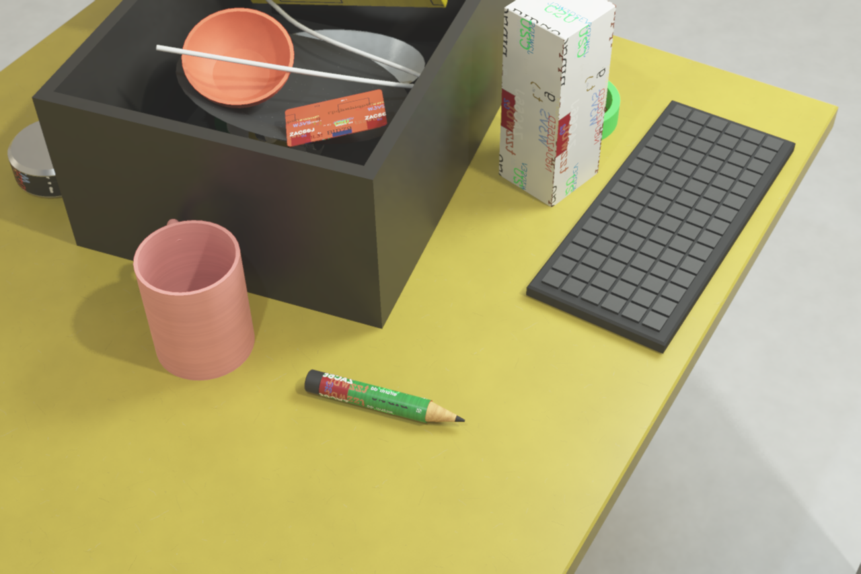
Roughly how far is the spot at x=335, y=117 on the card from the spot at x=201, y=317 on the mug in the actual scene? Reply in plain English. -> Somewhere around 21.7 cm.
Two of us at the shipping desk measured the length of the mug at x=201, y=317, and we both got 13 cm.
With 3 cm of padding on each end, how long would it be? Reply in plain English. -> That comes to 19 cm.
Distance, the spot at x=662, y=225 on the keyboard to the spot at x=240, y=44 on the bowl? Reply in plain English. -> It comes to 41.2 cm.
